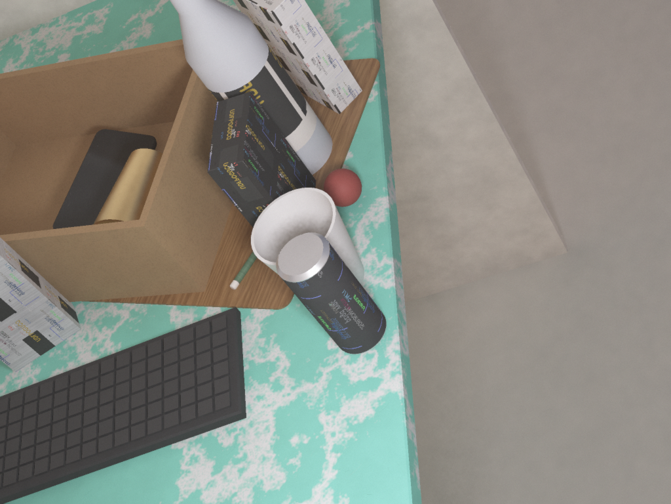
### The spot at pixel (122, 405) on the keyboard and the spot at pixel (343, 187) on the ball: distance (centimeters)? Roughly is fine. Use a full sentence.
Going straight from the spot at pixel (122, 405) on the keyboard to the spot at pixel (343, 187) on the ball covers 31 centimetres.

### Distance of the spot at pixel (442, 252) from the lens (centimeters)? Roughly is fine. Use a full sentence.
The z-distance from the camera to the spot at pixel (442, 252) is 226 centimetres.

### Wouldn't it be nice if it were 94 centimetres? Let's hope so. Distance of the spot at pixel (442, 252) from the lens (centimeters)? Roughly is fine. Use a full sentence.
The distance between the lens and the spot at pixel (442, 252) is 226 centimetres.

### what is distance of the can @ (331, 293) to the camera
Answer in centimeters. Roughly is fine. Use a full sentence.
The scene depth at the can @ (331, 293) is 116 centimetres.

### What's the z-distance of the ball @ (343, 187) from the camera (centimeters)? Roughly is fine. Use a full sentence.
The z-distance from the camera to the ball @ (343, 187) is 132 centimetres.

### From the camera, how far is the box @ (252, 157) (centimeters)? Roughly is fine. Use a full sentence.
Seen from the camera, the box @ (252, 157) lies at a depth of 125 centimetres.

